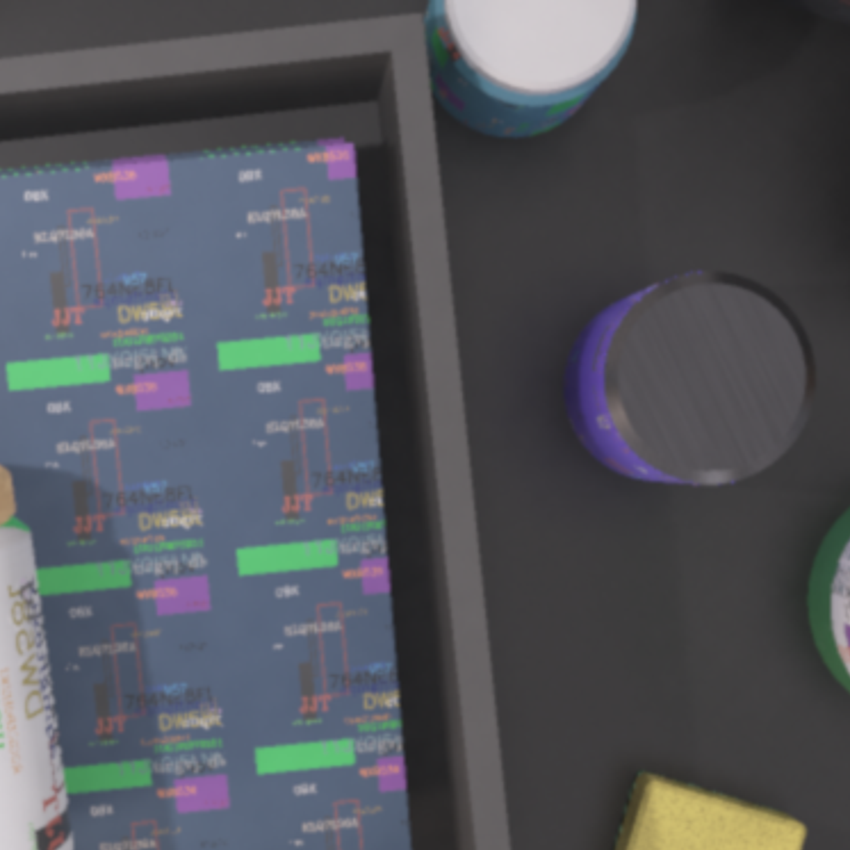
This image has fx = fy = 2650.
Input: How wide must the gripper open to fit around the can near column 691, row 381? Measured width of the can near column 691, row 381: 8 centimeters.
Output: 8 centimeters.
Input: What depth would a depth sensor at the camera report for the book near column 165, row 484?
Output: About 105.8 centimeters.
